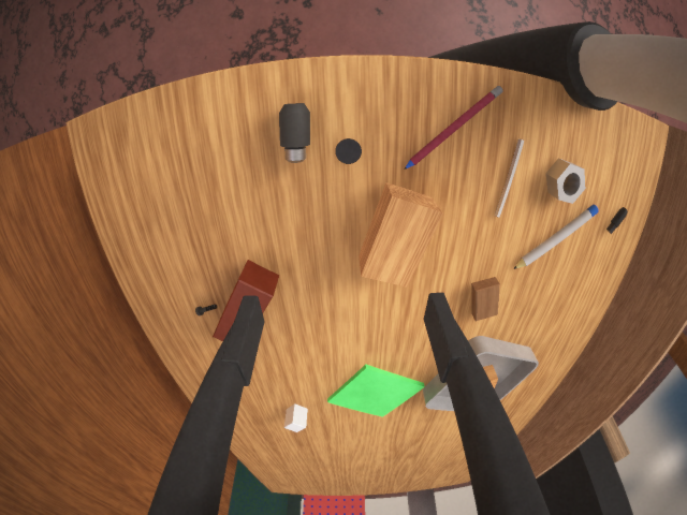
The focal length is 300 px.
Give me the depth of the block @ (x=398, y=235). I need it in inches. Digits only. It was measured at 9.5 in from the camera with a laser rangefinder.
9.5
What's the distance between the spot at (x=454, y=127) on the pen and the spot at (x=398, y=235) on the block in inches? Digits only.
4.1
